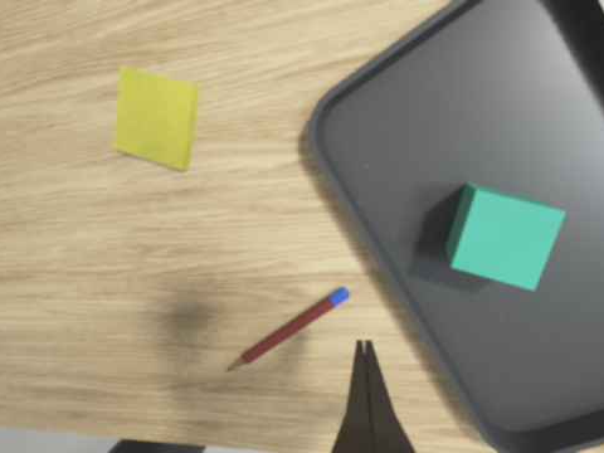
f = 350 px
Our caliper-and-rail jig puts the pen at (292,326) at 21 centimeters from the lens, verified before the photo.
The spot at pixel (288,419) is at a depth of 23 centimeters.
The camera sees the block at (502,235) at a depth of 14 centimeters.
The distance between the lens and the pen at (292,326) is 21 centimeters.
